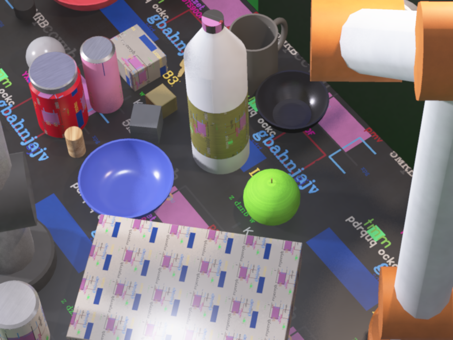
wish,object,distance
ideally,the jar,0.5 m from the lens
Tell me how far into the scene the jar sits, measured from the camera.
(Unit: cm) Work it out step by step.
Actual size ~ 12.2 cm
Edge pixels: (48, 52), (67, 128)
Size in pixels = sqrt((67 - 48)**2 + (128 - 52)**2) = 78 px
Focal length ~ 1330 px
Distance from the camera = focal length * actual size / size in pixels = 1330 * 12.2 / 78 = 208.0 cm
